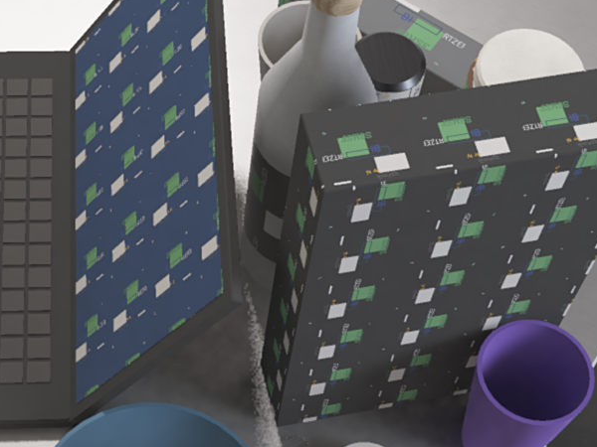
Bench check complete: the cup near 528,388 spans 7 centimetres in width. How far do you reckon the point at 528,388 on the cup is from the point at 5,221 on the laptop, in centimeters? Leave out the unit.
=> 39.4
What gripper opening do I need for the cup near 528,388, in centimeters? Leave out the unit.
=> 7
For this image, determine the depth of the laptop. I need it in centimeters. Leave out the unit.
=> 105.4
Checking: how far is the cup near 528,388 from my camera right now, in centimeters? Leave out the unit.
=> 98
